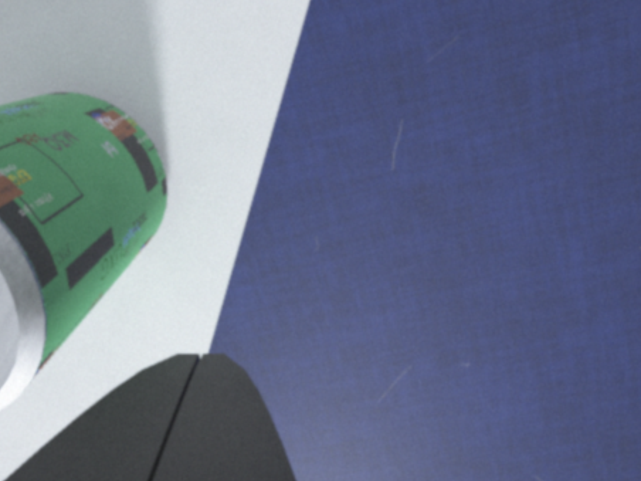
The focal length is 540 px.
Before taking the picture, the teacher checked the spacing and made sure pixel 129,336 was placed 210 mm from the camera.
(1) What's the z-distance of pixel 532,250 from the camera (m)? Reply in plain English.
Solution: Depth: 0.192 meters.
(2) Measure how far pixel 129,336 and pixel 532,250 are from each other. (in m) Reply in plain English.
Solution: 0.153 meters
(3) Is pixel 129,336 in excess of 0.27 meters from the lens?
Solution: no
